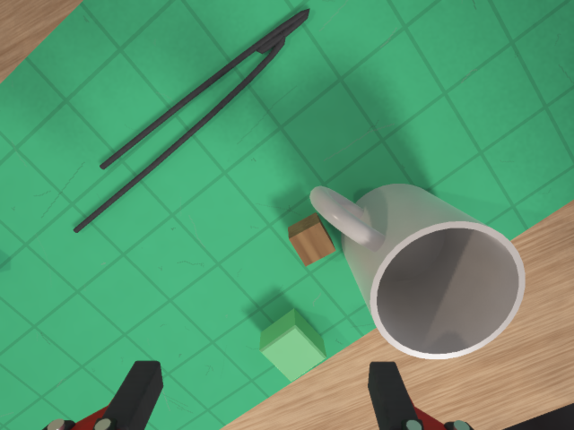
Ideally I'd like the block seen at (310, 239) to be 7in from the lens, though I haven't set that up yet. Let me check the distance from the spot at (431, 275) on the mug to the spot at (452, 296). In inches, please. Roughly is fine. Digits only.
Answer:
1
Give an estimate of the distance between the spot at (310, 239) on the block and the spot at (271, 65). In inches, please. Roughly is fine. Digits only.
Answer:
4
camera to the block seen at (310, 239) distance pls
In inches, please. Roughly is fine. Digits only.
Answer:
8
